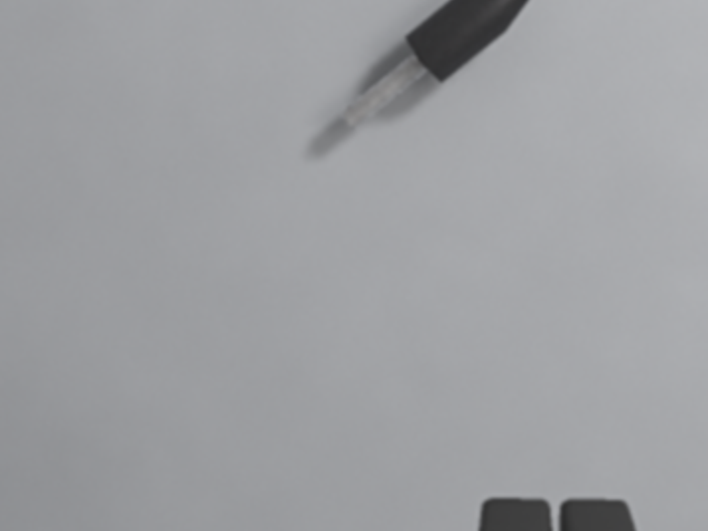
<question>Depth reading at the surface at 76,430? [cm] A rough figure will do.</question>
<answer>Roughly 25 centimeters</answer>
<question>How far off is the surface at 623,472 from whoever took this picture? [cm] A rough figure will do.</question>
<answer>Roughly 23 centimeters</answer>
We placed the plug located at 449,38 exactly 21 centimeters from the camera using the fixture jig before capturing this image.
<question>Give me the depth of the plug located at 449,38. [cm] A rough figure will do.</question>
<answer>21 centimeters</answer>
